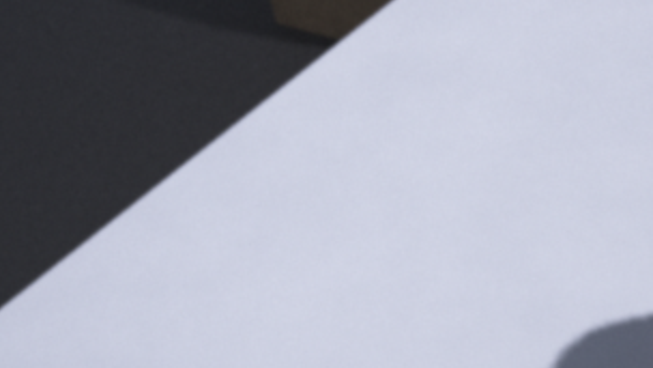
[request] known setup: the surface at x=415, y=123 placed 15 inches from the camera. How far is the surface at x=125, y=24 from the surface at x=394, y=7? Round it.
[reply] 63 inches
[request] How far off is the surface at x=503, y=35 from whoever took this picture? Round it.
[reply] 16 inches
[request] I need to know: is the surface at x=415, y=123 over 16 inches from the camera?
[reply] no
